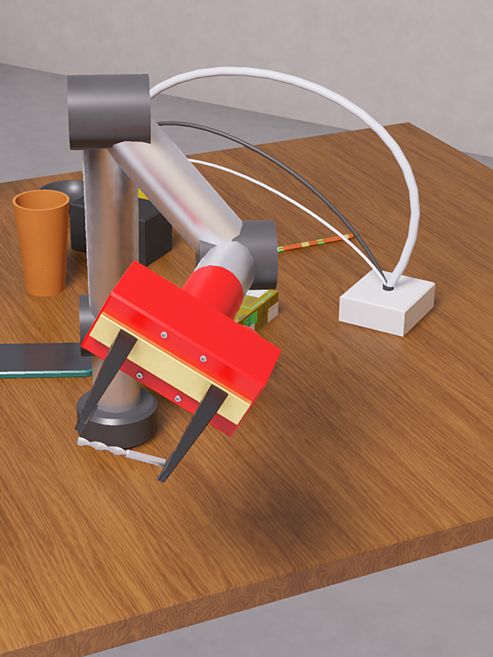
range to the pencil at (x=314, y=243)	6.2 feet
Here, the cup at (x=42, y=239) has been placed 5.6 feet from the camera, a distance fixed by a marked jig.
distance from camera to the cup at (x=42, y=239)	5.6 feet
